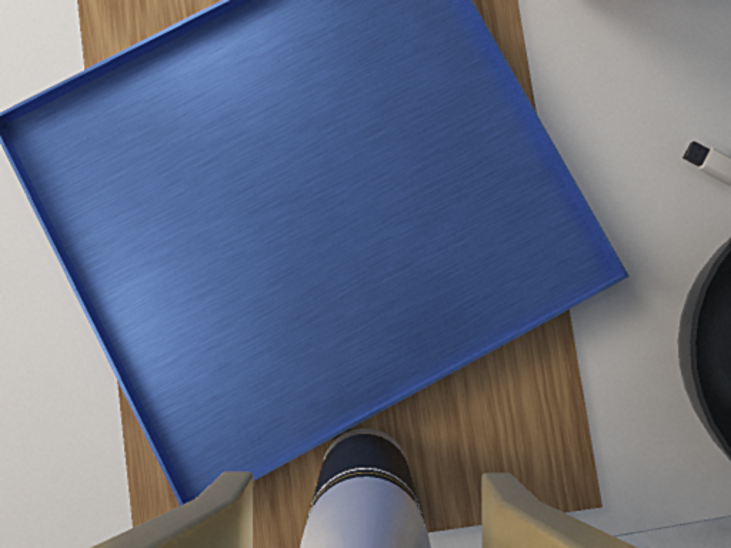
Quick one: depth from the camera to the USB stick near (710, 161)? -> 333mm
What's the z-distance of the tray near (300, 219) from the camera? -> 333mm
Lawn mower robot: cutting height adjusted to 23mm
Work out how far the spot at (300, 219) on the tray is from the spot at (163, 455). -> 169mm
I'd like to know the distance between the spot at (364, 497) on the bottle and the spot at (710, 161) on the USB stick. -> 302mm
